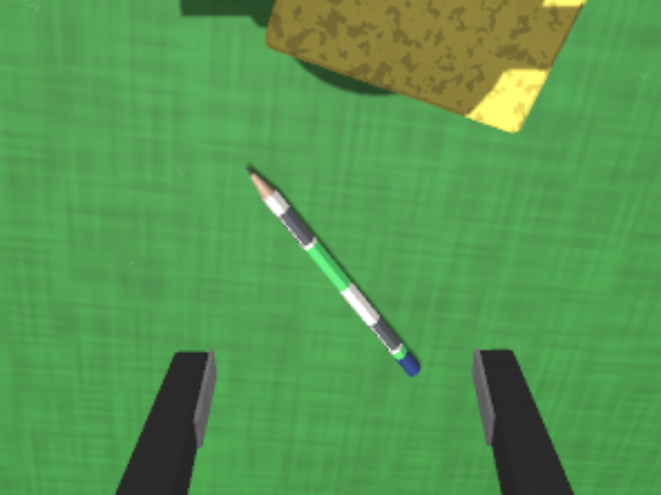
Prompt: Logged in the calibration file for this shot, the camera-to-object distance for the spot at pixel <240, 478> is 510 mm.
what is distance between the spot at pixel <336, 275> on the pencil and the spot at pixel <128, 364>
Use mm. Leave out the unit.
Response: 142

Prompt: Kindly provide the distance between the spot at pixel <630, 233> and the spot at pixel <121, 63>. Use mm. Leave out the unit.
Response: 283

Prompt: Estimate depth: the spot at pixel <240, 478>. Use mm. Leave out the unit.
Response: 510

